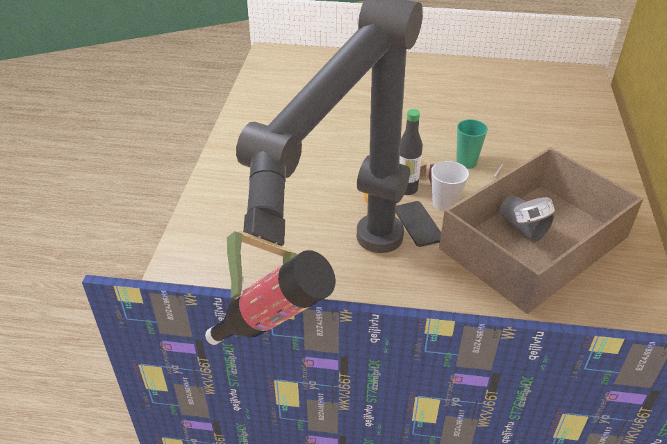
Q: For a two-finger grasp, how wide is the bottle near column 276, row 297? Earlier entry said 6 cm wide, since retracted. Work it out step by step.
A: Depth ≈ 103.5 cm
Endpoints: (255, 282), (281, 322)
Span in pixels = √((281 − 255)² + (322 − 282)²) = 48 px
Focal length ≈ 680 px
Physical span = depth × span in pixels ÷ focal length = 103.5 × 48 ÷ 680 = 7.3 cm
